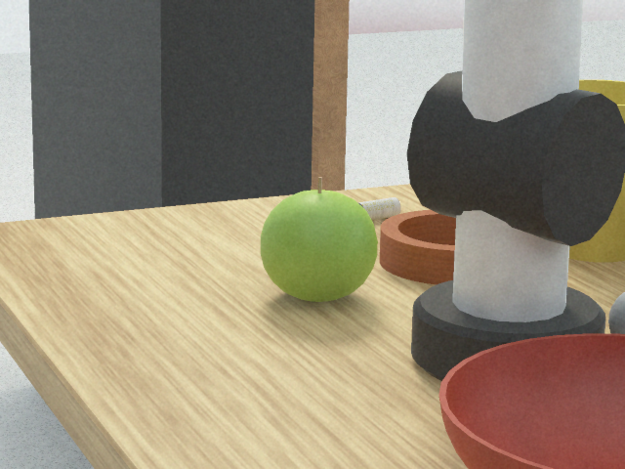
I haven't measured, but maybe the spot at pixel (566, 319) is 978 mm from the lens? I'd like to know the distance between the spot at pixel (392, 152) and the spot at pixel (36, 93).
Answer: 1815 mm
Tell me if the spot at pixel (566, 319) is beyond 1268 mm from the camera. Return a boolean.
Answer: False
